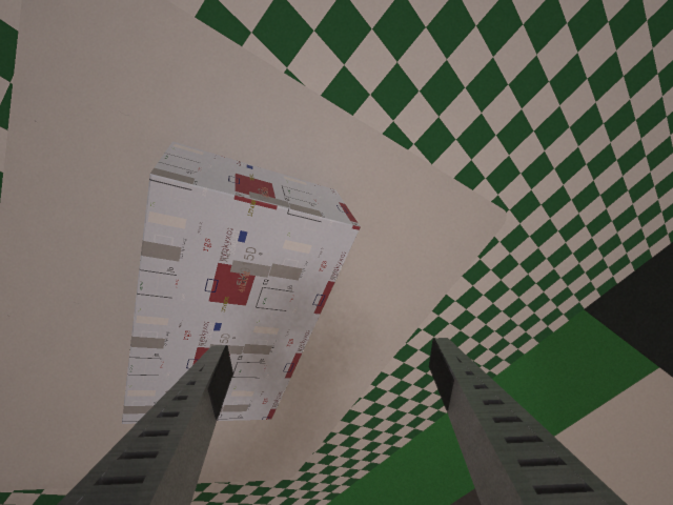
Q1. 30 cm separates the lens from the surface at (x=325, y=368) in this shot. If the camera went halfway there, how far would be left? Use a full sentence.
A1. That would be 15 cm.

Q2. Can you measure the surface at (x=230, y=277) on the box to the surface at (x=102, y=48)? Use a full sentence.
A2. Measured point to point, the surface at (x=230, y=277) on the box and the surface at (x=102, y=48) are 11.5 cm apart.

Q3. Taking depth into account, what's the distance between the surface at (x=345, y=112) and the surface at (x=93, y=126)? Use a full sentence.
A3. Measured point to point, the surface at (x=345, y=112) and the surface at (x=93, y=126) are 12.8 cm apart.

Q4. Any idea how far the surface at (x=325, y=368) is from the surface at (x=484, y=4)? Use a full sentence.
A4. Taking depth into account, the surface at (x=325, y=368) and the surface at (x=484, y=4) are 29.3 cm apart.

